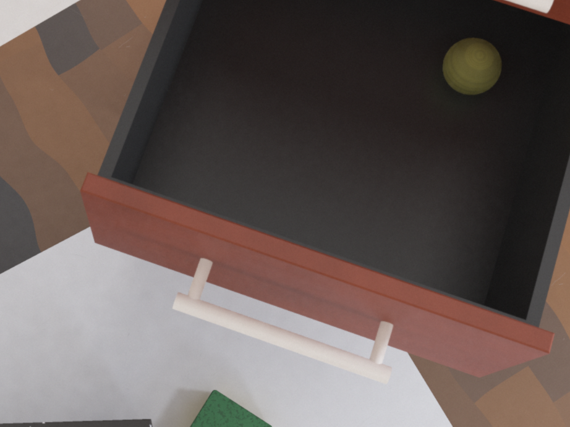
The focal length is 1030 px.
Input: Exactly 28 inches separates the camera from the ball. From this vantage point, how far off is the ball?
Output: 28 inches
